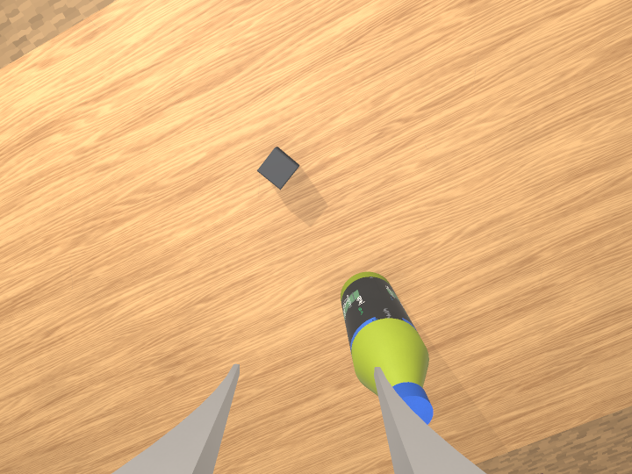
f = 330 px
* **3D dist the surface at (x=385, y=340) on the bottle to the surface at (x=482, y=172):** 22 cm
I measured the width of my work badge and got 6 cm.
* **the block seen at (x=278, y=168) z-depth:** 32 cm
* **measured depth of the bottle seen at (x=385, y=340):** 26 cm
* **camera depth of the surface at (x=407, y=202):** 36 cm
